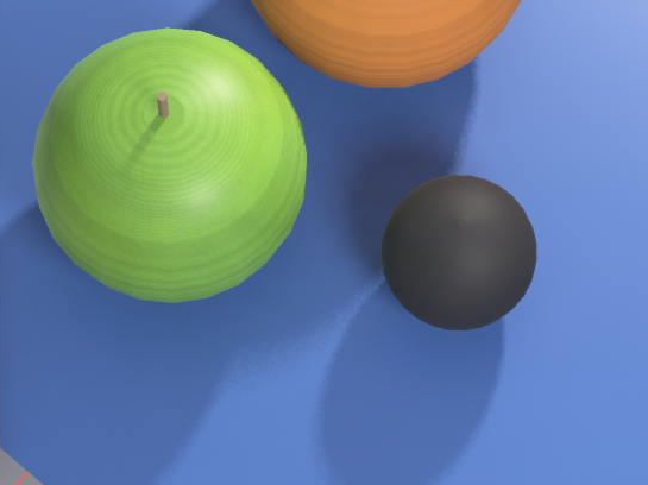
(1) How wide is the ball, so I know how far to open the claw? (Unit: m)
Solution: 0.039 meters
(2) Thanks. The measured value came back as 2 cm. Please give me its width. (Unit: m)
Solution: 0.02 meters
